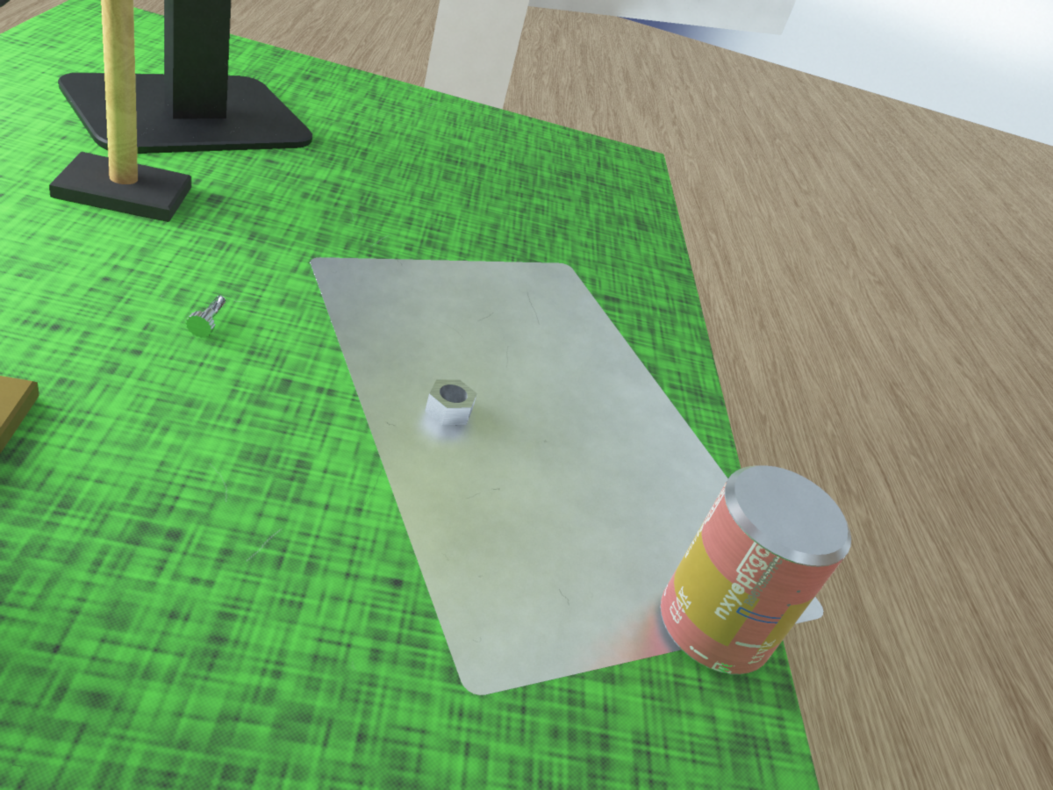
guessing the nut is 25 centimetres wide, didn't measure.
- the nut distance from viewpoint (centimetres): 60.4
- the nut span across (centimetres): 3.2
